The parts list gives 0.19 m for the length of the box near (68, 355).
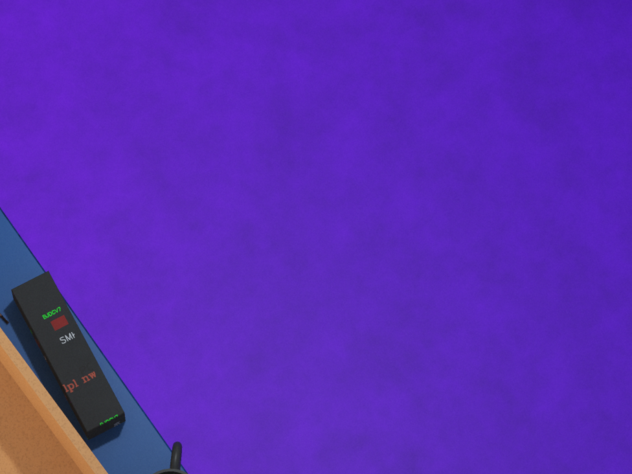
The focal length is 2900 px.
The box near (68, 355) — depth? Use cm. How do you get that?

True size: about 19.0 cm (given)
Opposite edges: (29, 280), (108, 429)
Size in pixels = sqrt((108 - 29)^2 + (429 - 280)^2) = 169 px
Depth = focal length * true size / size in pixels = 2900 * 19.0 / 169 = 326.0 cm
